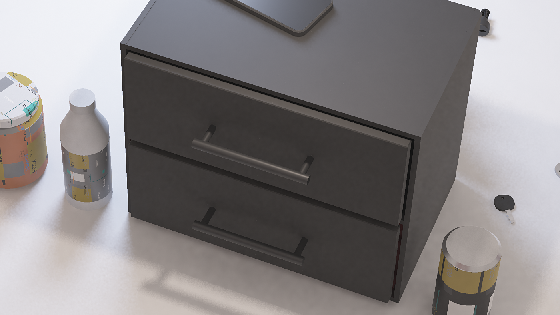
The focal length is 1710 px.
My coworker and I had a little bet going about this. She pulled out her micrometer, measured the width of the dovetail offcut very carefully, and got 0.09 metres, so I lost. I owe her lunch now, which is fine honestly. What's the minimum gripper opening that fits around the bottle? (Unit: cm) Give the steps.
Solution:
Depth ≈ 199.1 cm
Edges: (61, 151), (110, 147)
Apparent span = √((110 − 61)² + (151 − 147)²) = 49 px
Physical span = depth × apparent span / focal length = 199.1 × 49 / 1710 = 5.7 cm
